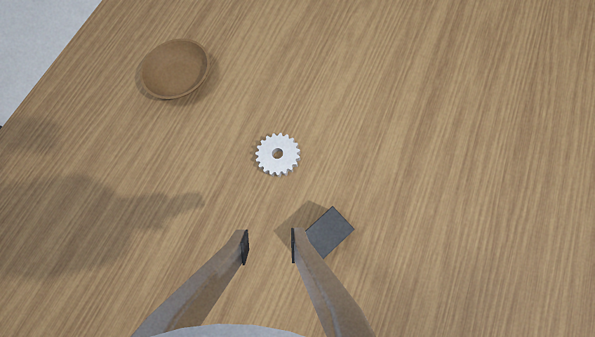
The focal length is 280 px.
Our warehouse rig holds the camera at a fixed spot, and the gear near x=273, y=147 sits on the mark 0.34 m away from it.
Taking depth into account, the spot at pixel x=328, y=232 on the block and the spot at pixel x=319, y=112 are 0.159 m apart.
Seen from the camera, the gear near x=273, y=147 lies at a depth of 0.34 m.
